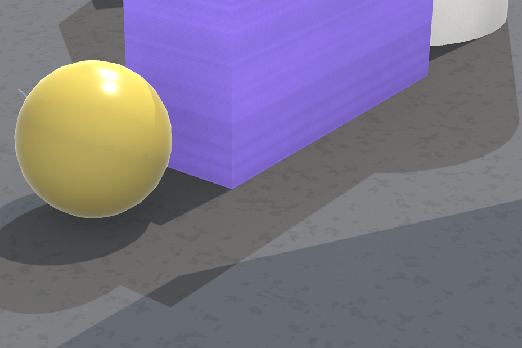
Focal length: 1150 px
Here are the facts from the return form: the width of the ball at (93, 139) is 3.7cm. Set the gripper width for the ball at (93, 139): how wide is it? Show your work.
Physical size = 3.7 cm, as given
So the width is 3.7 cm.
